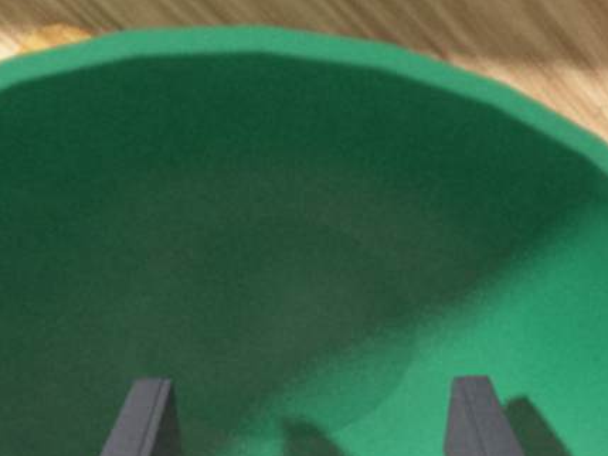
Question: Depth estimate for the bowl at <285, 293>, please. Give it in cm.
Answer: Approximately 14.9 centimetres.

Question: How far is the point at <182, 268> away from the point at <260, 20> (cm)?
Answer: approx 6.2 centimetres

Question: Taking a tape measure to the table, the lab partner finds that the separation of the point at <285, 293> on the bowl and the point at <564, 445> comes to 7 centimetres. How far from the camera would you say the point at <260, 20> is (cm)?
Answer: The depth is 11.2 centimetres.

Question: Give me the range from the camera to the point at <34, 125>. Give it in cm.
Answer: 8.7 centimetres from the camera.

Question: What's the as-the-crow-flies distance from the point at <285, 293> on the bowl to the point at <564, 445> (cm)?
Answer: Straight line: 7 centimetres.

